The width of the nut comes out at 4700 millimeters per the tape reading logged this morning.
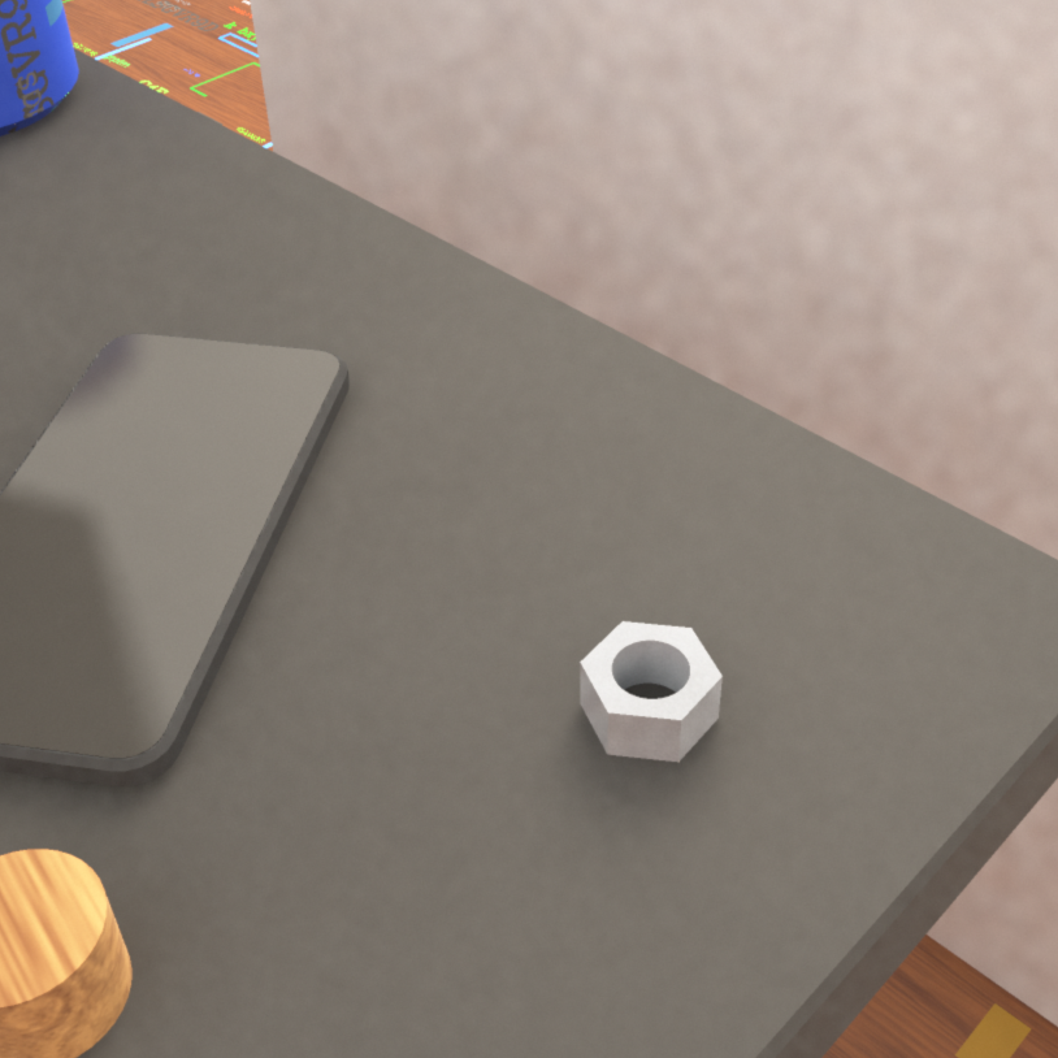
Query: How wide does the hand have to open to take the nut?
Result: Roughly 28 millimeters. The 4700 millimeters figure must have the wrong number or unit.
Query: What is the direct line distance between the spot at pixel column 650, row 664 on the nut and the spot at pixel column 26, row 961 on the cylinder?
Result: Roughly 135 millimeters.
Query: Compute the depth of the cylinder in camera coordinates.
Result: Roughly 244 millimeters.
